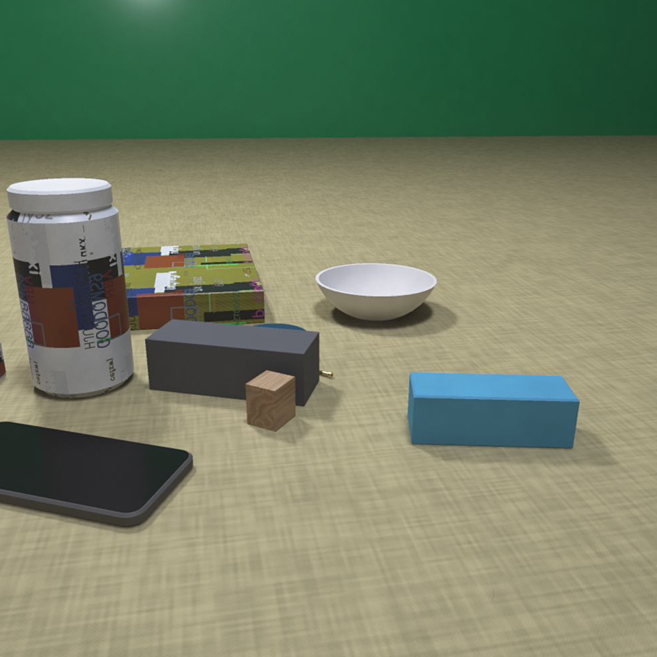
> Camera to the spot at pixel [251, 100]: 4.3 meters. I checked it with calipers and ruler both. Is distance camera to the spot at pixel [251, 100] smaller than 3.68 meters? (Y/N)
N
